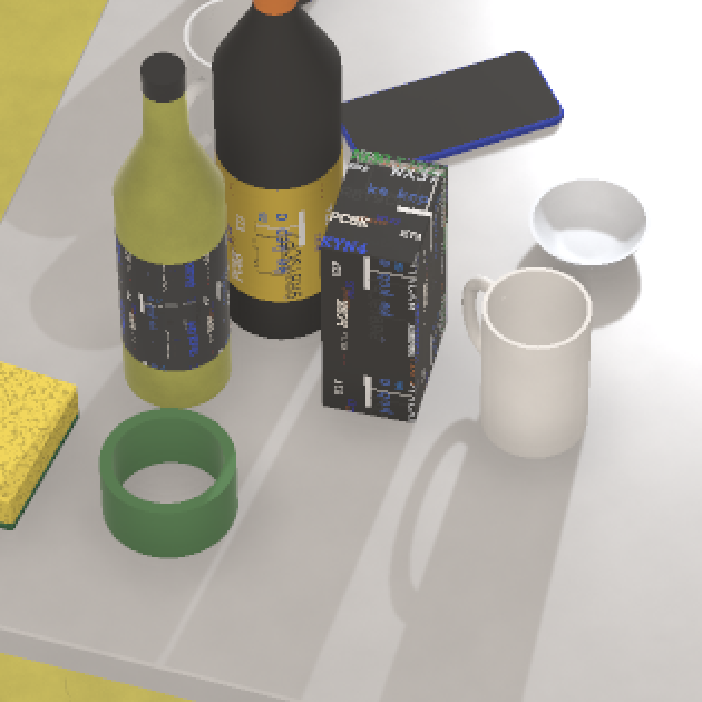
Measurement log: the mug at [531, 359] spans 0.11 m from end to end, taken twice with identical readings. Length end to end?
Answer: 0.11 m.
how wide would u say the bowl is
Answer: 0.07 m.
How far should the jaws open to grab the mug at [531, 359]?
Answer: 0.06 m.
